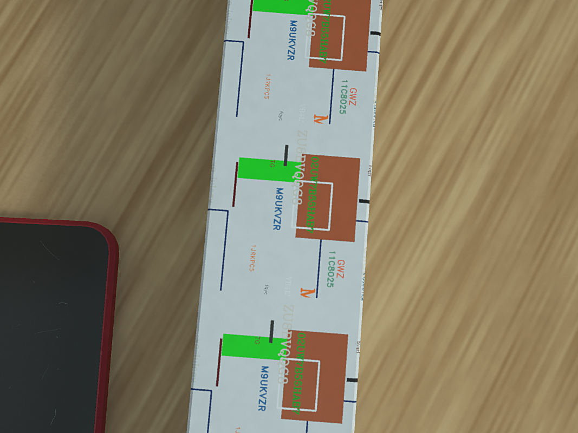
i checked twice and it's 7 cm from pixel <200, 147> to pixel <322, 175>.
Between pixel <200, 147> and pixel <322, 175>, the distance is 7 cm.
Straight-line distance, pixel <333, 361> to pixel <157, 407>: 8 cm.
